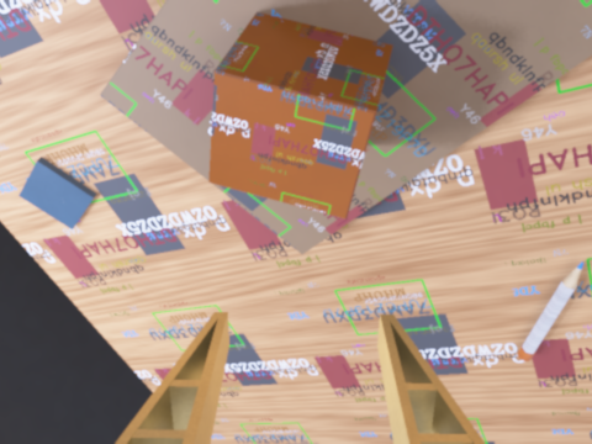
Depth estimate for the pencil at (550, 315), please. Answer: Seen from the camera, the pencil at (550, 315) lies at a depth of 40.5 centimeters.
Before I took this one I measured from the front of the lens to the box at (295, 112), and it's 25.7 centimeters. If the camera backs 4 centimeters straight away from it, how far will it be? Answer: Going by the figure you gave, it's 29.7 centimeters.
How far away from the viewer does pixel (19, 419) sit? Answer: The depth at pixel (19, 419) is 69.6 centimeters.
